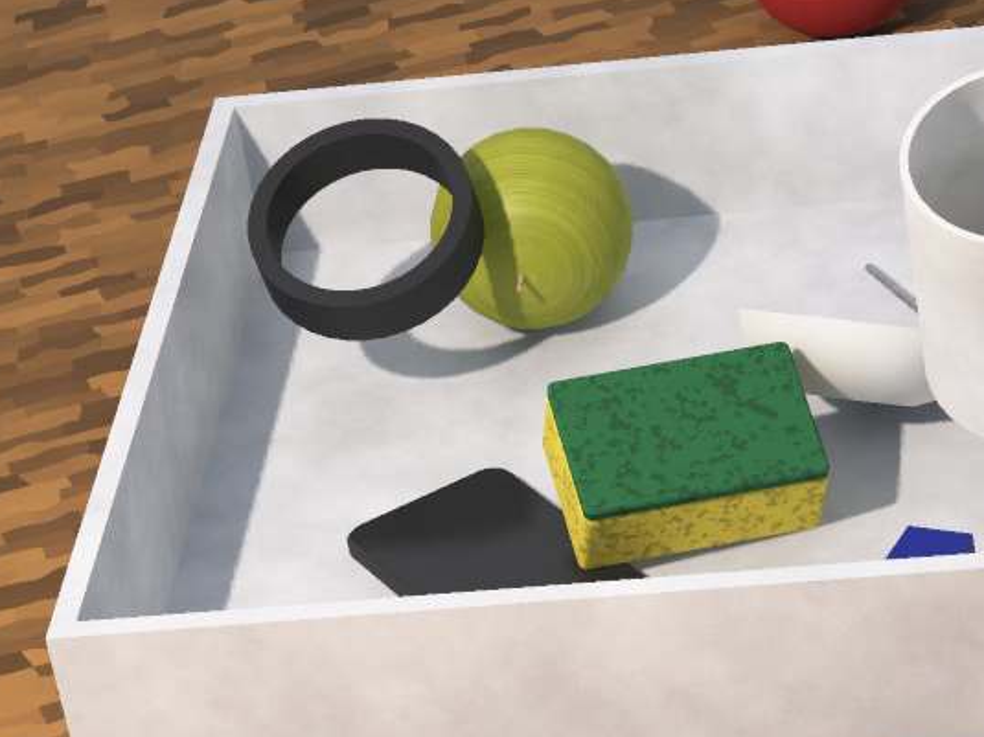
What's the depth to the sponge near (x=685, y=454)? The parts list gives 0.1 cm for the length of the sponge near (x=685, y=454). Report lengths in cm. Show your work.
0.1 cm can't be right, so I'll go by the picture.
Physical size ≈ 10.0 cm
Endpoints: (554, 478), (817, 430)
Size in pixels = √((817 − 554)² + (478 − 430)²) = 267 px
Focal length ≈ 5180 px
Distance from the camera = focal length × physical size / size in pixels = 5180 × 10.0 / 267 = 194.0 cm
